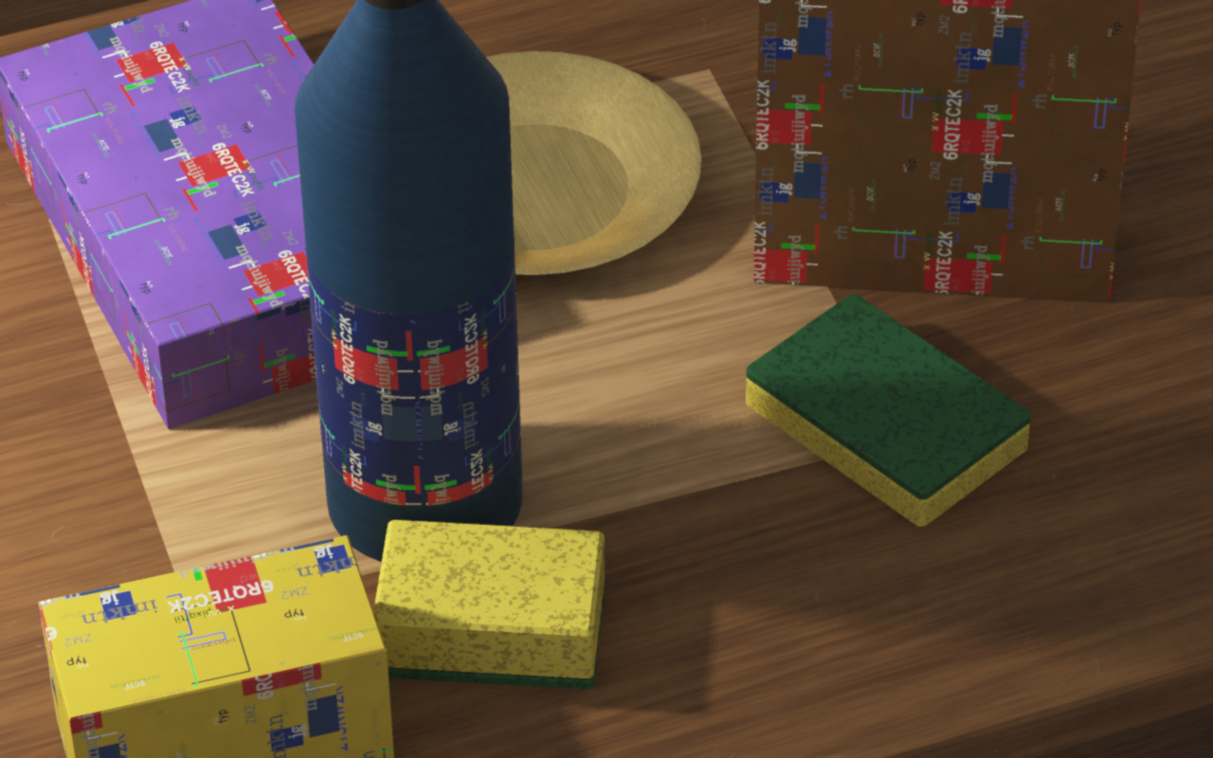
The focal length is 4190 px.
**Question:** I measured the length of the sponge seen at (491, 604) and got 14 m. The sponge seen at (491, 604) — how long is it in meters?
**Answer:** Roughly 0.1 m. The 14 m figure must have the wrong number or unit.

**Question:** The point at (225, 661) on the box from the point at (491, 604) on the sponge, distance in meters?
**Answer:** Roughly 0.13 m

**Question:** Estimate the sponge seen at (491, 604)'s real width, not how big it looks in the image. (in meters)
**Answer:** Roughly 0.07 m

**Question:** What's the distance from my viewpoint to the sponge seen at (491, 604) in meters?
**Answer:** Roughly 1.78 m

